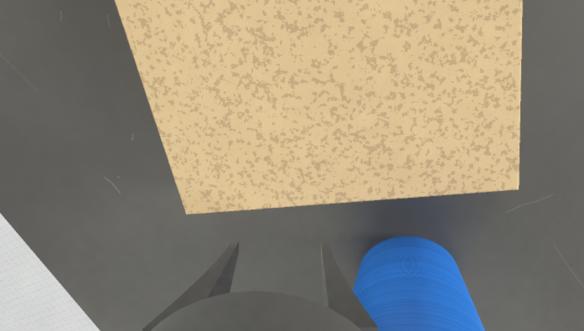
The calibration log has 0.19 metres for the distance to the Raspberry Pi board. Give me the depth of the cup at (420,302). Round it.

0.16 metres

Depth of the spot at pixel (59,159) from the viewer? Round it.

0.24 metres

